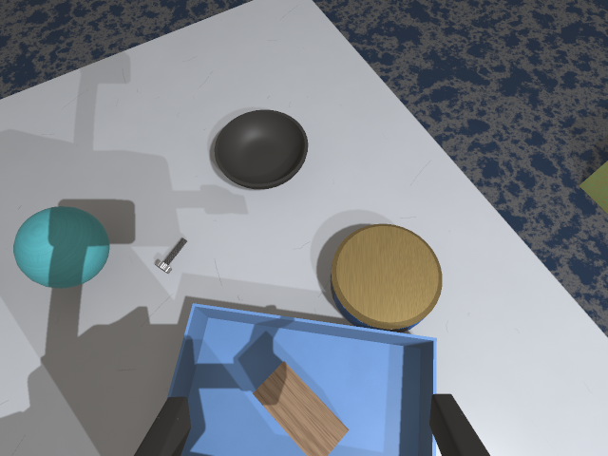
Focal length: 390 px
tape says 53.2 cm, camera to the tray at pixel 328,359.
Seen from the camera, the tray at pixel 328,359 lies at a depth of 53.2 cm.
